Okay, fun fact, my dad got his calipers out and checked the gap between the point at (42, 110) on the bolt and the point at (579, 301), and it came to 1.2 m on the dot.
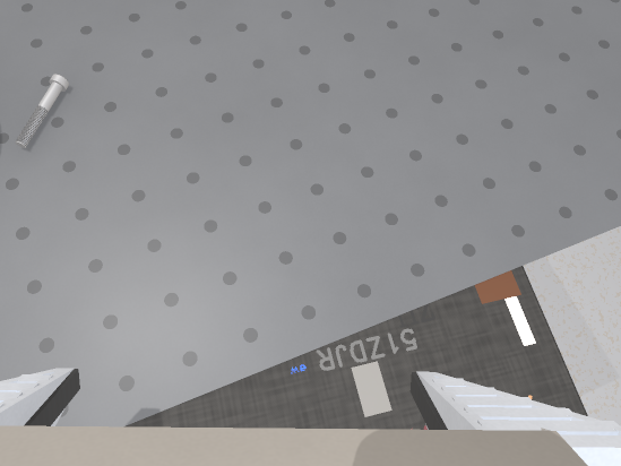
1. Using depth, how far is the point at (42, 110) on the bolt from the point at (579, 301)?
1.2 m
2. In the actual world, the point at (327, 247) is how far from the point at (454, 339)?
0.065 m
